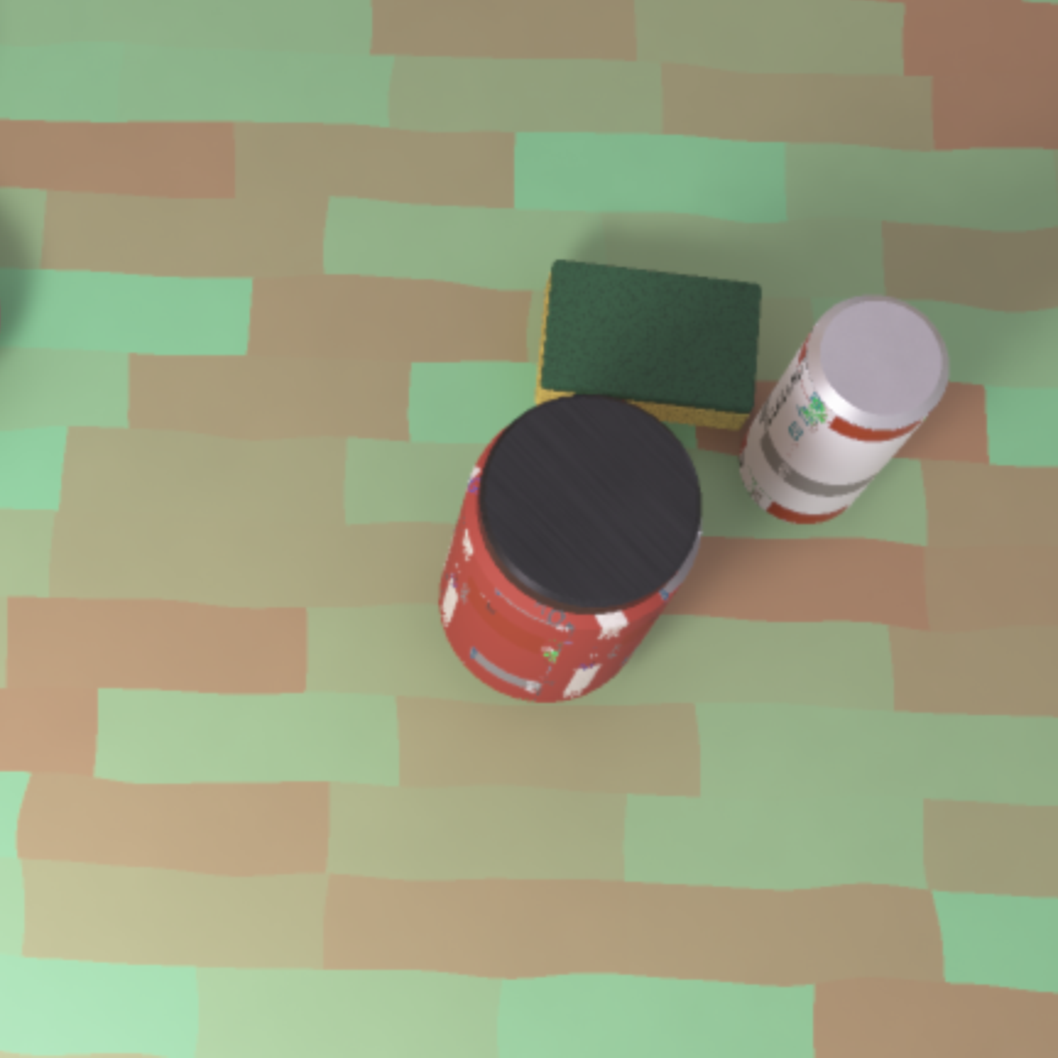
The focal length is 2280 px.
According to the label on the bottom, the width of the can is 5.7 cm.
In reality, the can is 5.7 cm wide.
